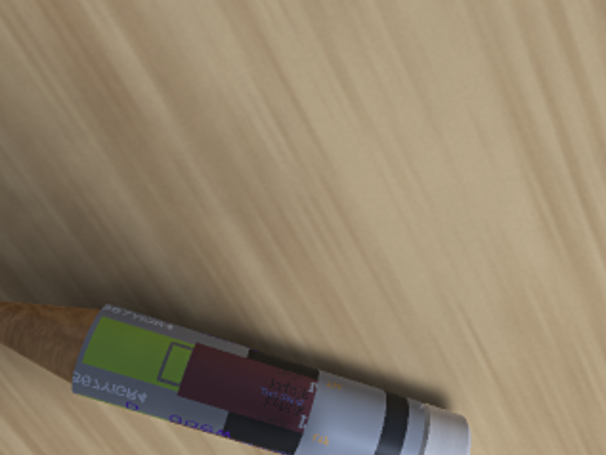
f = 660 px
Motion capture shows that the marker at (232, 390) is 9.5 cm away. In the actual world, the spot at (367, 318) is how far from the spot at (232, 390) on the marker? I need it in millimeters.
~24 mm

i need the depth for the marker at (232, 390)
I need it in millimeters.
95 mm

